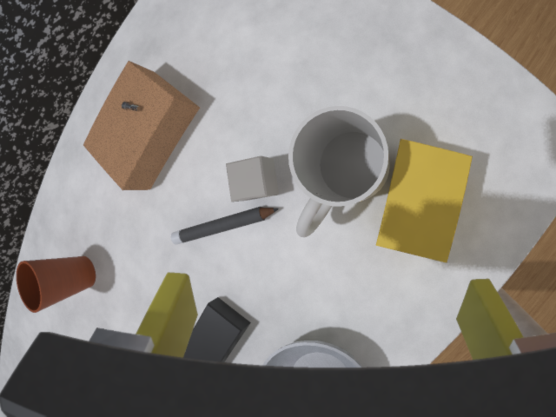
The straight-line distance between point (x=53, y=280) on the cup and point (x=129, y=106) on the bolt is 9 in.
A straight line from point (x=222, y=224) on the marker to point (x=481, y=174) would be 10.1 in long.
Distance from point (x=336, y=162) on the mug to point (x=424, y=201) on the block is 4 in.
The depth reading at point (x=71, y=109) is 22.9 in.
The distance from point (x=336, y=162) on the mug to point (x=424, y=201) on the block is 4 in.
